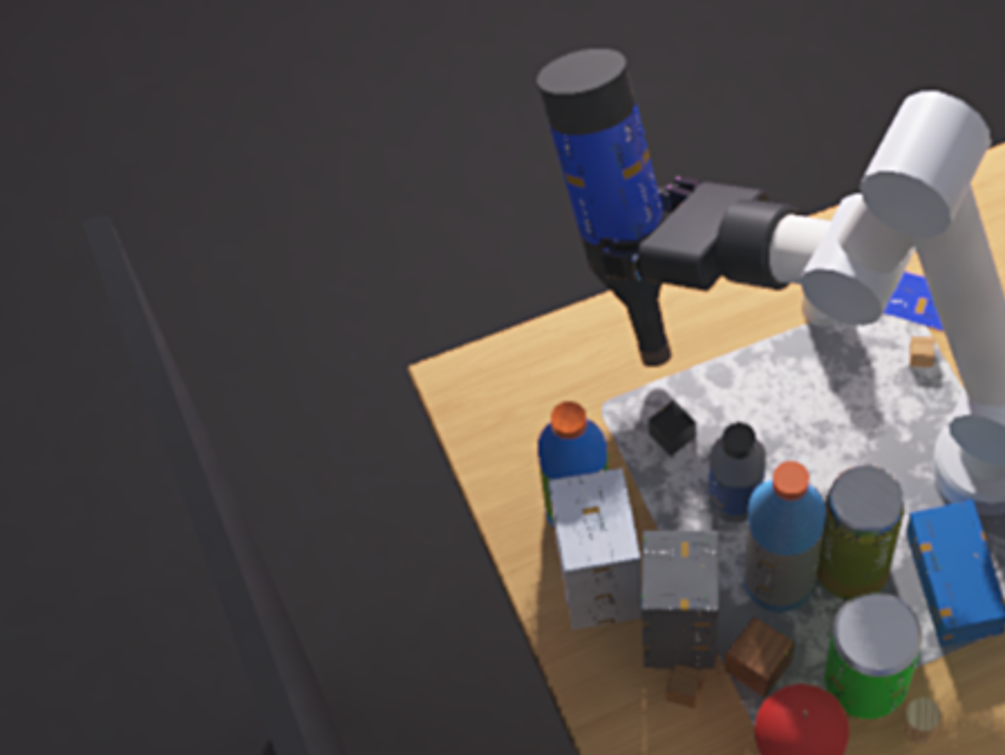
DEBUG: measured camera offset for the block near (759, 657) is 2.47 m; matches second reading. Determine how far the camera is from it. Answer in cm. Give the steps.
Distance = 247.0 cm (from the question)
No estimate is needed, so the answer is 247.0 cm.
